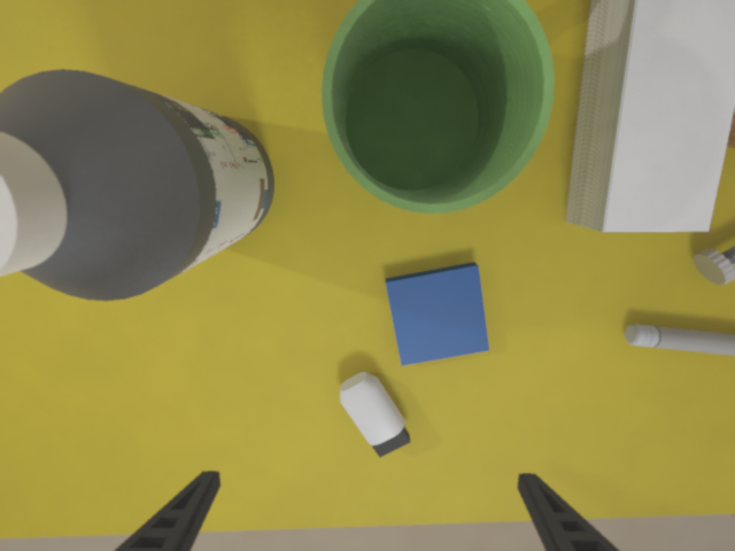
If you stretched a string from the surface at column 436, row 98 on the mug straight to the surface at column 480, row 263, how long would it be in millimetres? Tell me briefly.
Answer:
Approximately 86 millimeters.
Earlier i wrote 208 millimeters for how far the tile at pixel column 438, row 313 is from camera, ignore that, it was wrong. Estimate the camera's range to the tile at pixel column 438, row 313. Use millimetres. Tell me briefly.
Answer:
218 millimeters.
